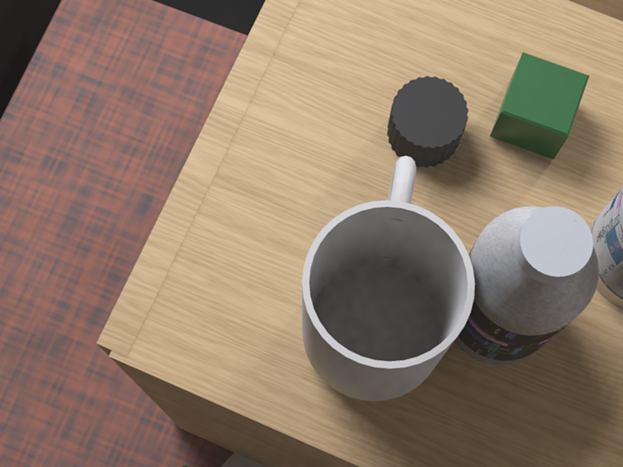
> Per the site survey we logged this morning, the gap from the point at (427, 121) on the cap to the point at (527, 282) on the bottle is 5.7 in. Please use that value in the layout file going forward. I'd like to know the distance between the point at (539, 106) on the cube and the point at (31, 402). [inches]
21.3
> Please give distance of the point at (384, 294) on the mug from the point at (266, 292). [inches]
2.5
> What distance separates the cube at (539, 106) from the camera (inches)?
23.1
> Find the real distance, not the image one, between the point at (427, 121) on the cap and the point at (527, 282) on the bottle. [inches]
5.7
